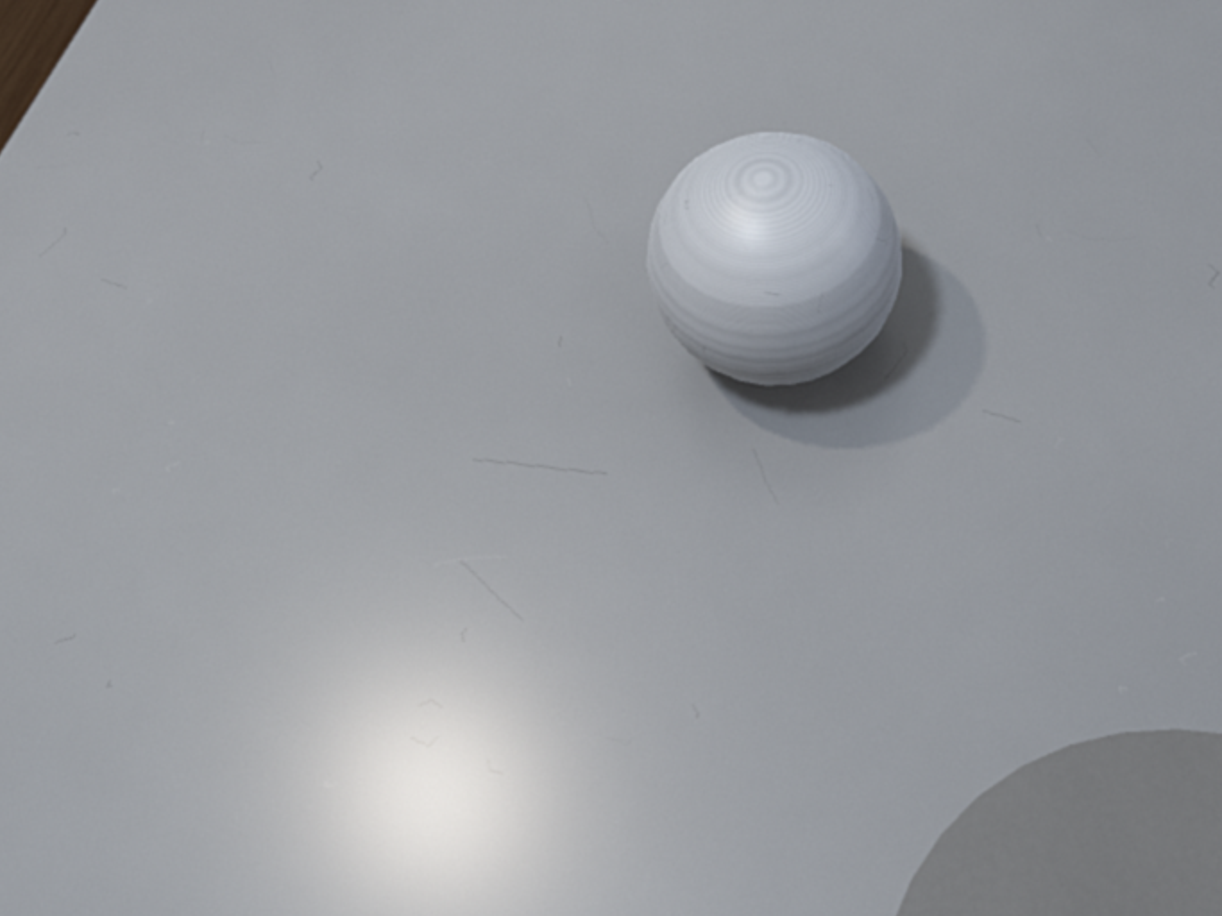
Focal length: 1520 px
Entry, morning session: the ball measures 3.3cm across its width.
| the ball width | 3.3cm |
